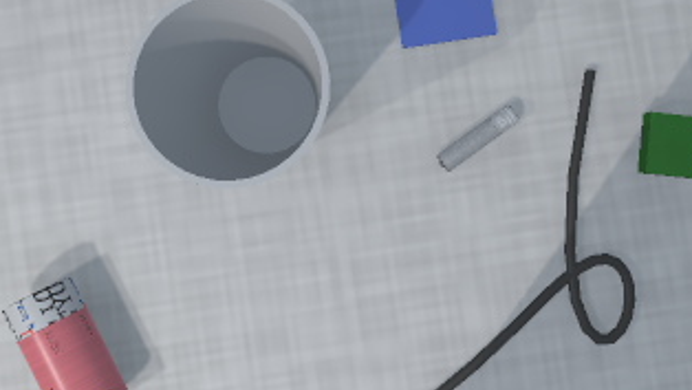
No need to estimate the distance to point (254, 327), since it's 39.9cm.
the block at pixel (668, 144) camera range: 37cm
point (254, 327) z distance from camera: 39.9cm
